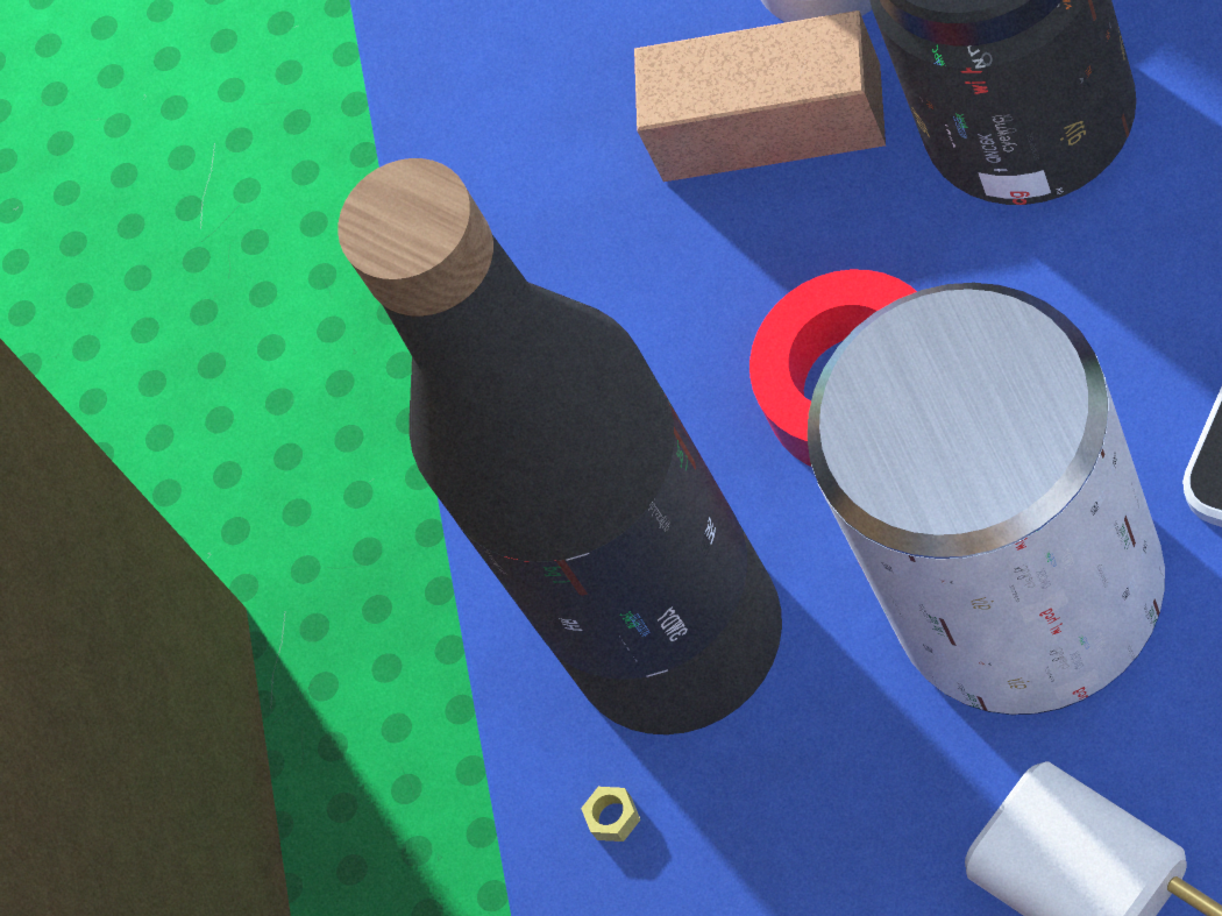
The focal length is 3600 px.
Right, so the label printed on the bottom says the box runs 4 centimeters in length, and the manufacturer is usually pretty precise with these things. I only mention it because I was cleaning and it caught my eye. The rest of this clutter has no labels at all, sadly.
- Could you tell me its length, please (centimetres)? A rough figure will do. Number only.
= 4
